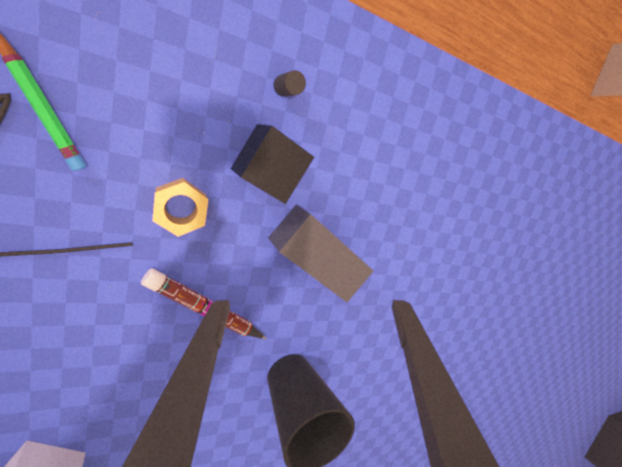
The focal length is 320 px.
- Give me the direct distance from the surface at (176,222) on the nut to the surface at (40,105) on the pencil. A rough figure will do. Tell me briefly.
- Somewhere around 11 centimeters.
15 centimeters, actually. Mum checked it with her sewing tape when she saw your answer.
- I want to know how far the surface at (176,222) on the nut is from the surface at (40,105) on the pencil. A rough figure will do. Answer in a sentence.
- That's given as 15 centimeters.
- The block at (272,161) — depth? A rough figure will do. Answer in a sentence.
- The camera is 32 centimeters from the block at (272,161).
